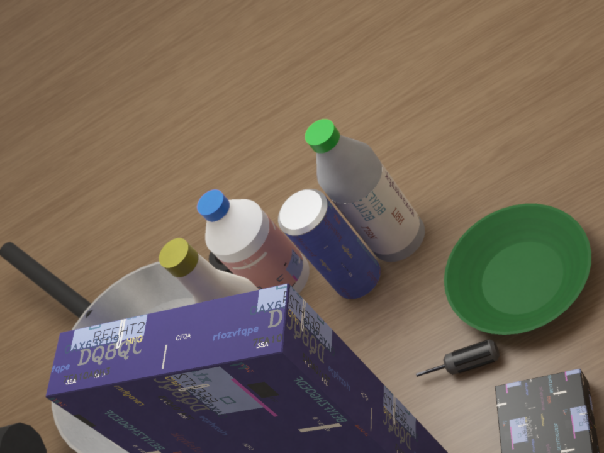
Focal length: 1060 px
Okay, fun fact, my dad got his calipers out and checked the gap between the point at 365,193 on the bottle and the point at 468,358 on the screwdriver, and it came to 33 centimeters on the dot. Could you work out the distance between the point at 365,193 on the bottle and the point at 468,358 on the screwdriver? 33 centimeters.
